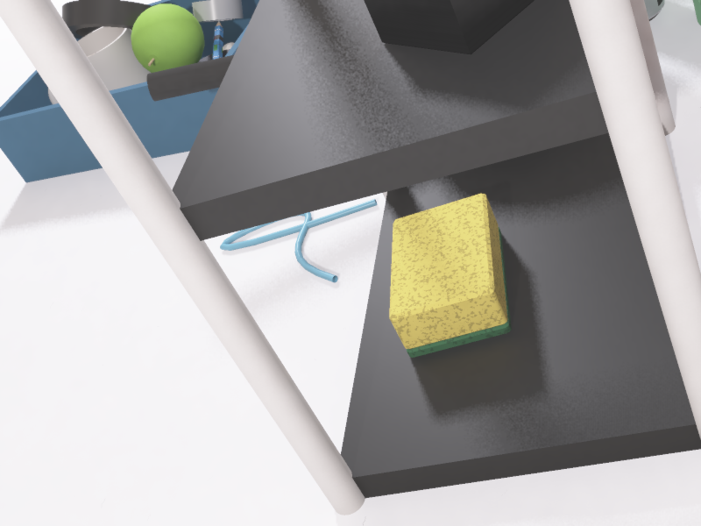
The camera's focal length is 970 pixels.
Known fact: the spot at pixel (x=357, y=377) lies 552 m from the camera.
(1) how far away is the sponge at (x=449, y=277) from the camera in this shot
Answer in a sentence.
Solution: I'd say 532 millimetres.
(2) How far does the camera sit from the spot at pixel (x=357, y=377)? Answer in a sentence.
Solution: About 552 millimetres, going by the photo. Is 552 m a typo?
